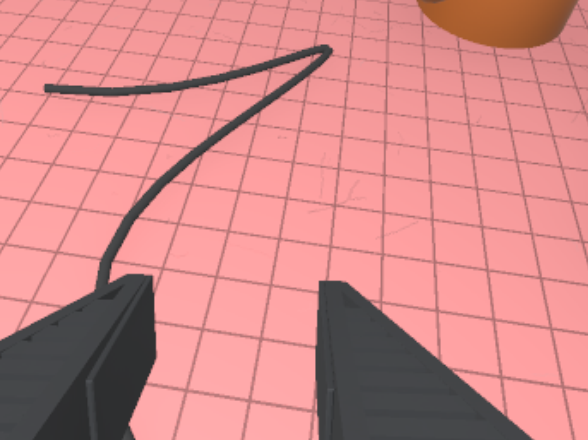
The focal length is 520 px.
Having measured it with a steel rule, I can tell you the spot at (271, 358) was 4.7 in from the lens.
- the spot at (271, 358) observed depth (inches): 4.7
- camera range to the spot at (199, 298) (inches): 5
